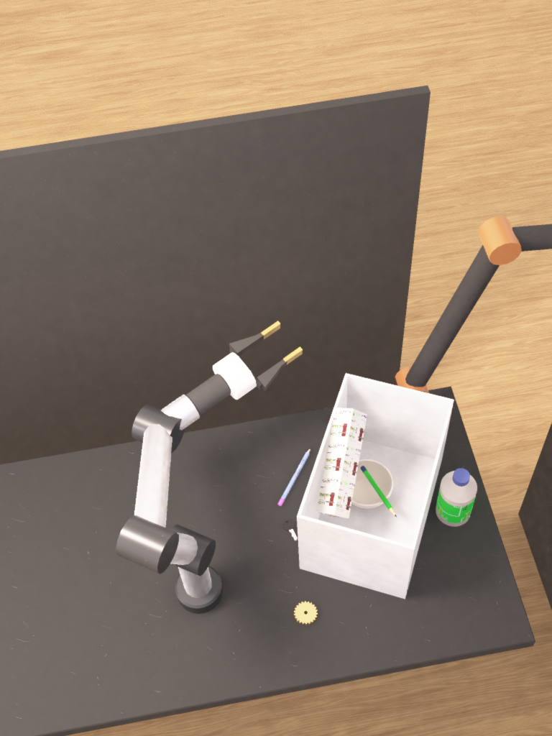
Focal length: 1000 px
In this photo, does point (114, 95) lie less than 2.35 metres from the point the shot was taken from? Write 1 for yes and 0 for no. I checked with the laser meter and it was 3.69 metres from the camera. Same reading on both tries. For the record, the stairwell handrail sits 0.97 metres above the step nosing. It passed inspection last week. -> 0.
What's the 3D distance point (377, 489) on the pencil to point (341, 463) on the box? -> 0.17 metres.
